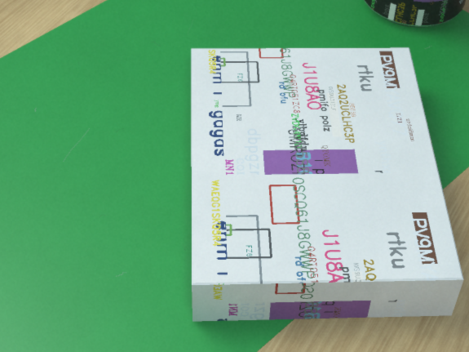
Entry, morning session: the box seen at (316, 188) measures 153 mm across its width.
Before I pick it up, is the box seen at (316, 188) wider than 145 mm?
Yes

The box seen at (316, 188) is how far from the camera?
It's 580 mm away.

